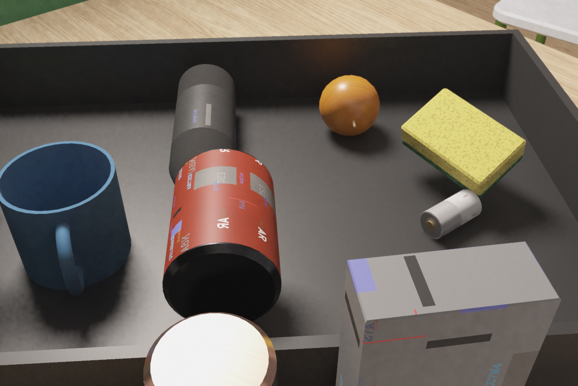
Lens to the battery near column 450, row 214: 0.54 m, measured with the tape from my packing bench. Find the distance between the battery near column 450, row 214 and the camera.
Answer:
The camera is 0.54 m from the battery near column 450, row 214.
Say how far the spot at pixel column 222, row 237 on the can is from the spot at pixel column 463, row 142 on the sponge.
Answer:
I get 0.27 m.
